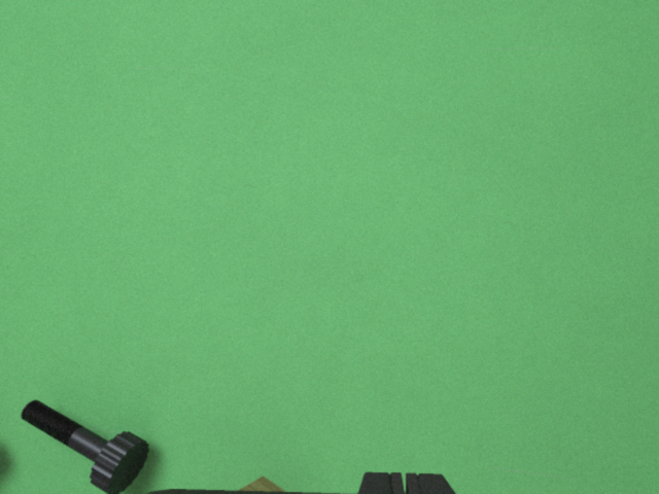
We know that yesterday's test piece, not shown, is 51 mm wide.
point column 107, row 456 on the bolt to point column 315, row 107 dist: 182 mm
